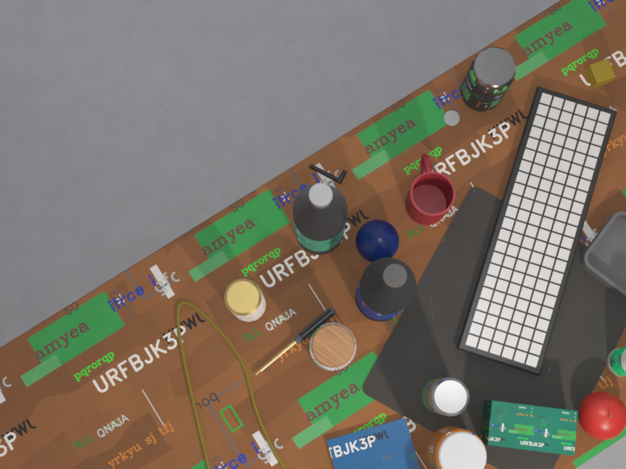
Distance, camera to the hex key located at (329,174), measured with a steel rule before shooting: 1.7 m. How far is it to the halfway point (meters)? 0.85 m.
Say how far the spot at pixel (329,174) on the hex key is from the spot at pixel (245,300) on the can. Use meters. 0.29 m.
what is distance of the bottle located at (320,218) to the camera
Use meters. 1.45 m.
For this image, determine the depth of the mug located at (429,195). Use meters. 1.7 m.
